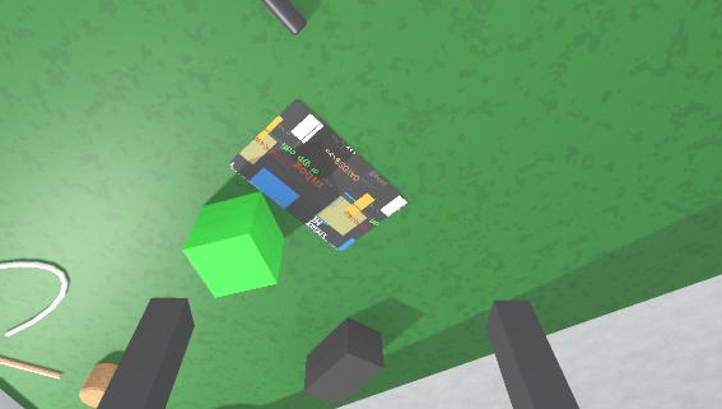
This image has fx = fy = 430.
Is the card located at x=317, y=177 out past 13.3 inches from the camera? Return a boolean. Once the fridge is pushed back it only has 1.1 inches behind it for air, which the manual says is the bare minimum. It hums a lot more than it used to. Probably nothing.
false
